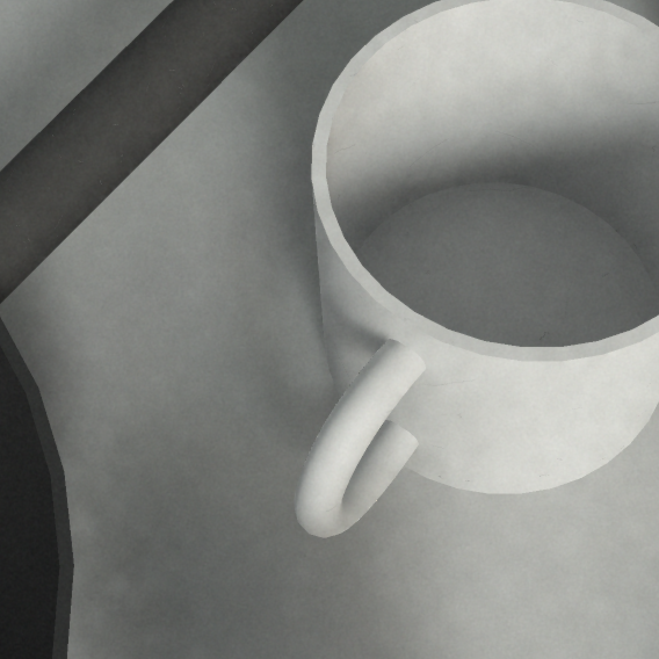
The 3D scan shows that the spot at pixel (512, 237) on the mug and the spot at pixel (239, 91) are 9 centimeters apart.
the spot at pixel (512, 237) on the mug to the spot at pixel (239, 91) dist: 9 centimeters.
